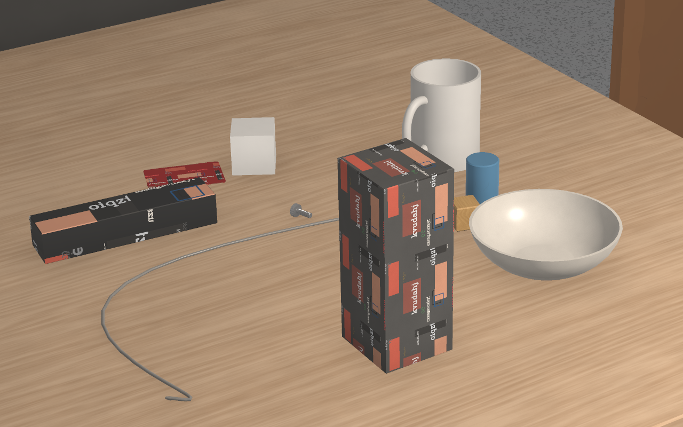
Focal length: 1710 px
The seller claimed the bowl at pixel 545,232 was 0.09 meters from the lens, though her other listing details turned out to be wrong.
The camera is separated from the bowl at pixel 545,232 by 1.77 meters.
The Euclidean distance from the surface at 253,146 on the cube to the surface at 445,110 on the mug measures 0.22 meters.
